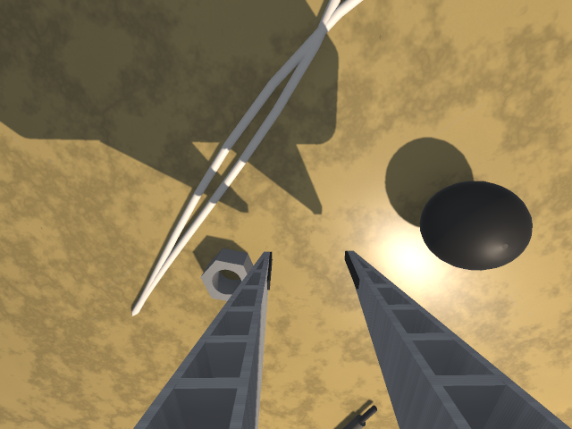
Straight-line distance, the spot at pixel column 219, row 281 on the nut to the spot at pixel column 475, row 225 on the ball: 5 in.
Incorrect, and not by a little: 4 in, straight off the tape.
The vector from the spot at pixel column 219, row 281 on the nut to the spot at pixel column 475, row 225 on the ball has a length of 4 in.
